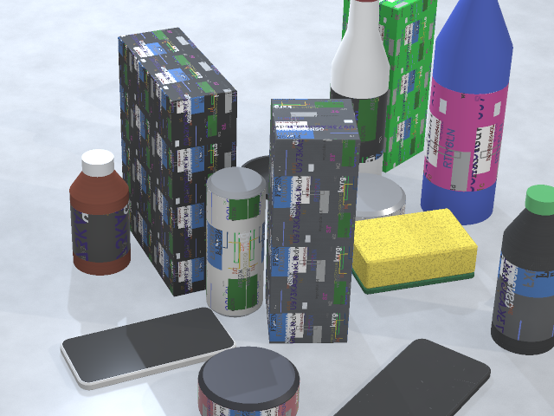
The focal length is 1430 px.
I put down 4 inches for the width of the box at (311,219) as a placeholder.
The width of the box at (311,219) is 3 inches.
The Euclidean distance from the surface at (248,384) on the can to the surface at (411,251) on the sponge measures 10 inches.
